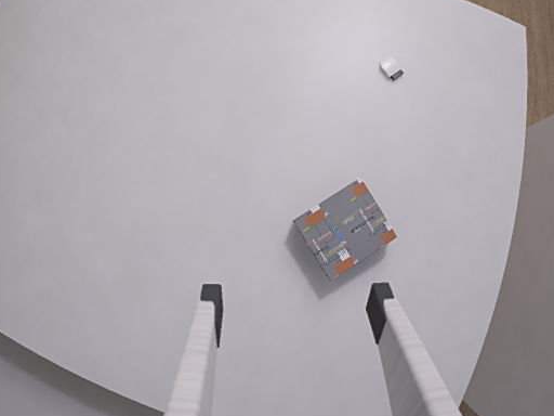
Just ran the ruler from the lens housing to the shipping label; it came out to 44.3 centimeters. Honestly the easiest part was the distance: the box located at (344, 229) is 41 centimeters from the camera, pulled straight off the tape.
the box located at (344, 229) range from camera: 41 centimeters
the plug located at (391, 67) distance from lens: 45.2 centimeters
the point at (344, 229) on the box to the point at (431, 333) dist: 19.2 centimeters
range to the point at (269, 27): 47.1 centimeters
